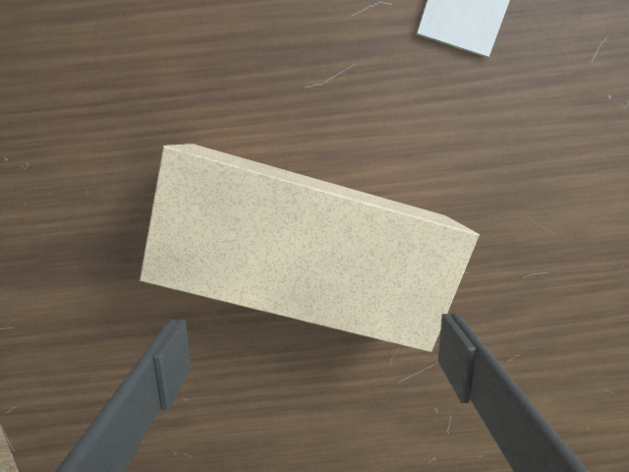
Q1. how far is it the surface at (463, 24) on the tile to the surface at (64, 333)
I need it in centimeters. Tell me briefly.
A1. About 34 cm, straight-line.

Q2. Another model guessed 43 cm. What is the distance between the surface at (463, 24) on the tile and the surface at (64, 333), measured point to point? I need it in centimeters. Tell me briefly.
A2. Estimated: 34 cm.

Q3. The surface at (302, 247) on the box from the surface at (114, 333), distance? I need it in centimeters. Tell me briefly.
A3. It's about 17 cm.

